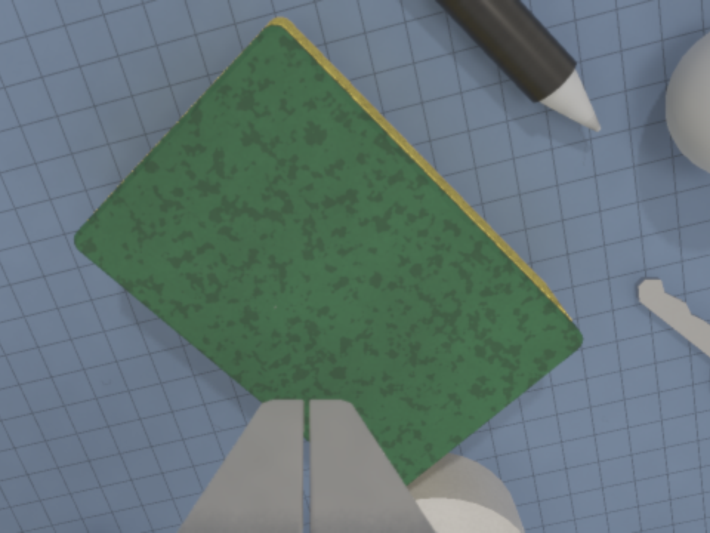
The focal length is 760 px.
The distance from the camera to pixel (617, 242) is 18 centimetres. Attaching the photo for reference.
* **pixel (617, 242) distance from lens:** 18 centimetres.
